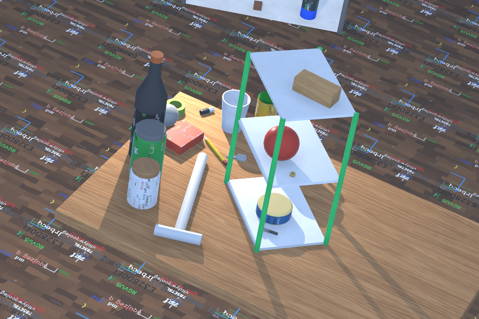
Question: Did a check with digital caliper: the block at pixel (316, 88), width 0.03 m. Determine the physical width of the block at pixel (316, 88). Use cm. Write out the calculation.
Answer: Physical size = 3.0 cm (from the question)
So the width is 3.0 cm.
